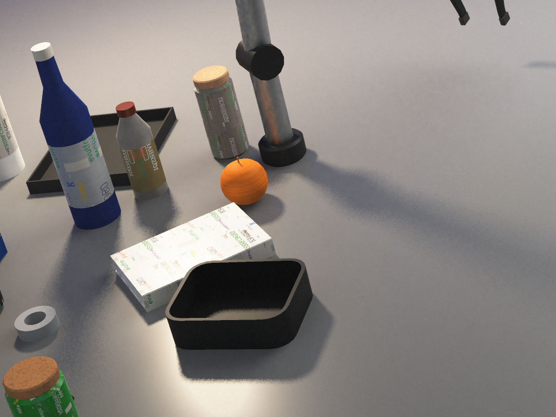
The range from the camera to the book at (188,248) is 7 ft.
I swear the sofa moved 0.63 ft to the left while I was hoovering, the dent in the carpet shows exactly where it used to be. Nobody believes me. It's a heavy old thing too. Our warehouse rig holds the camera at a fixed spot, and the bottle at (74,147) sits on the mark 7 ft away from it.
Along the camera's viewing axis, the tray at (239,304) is 6 ft out.
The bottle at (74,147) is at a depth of 7 ft.
